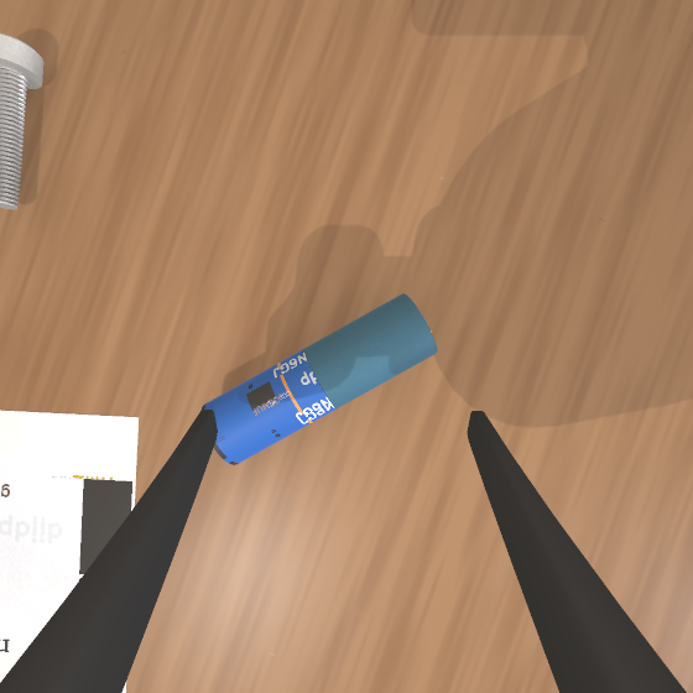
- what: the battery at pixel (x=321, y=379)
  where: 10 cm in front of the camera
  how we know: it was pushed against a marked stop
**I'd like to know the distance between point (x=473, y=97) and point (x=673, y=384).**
10.2 cm

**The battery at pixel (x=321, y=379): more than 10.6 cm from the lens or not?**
no

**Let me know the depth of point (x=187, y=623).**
11.9 cm

